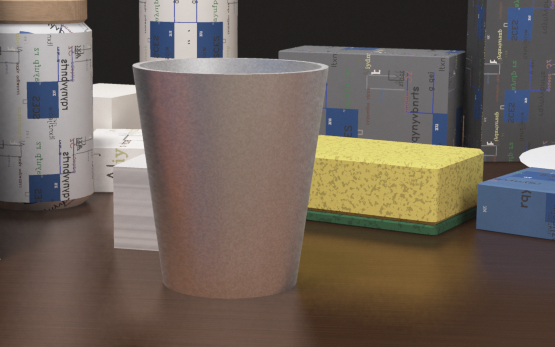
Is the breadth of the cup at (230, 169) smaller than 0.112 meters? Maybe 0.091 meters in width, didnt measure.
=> Yep.
